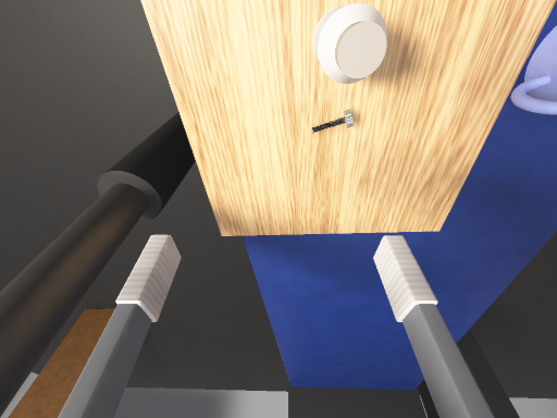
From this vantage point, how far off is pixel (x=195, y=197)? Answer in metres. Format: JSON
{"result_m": 1.24}

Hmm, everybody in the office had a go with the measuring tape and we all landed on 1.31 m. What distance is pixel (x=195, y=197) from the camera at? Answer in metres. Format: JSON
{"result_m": 1.31}

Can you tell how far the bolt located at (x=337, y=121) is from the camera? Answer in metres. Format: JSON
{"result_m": 0.27}

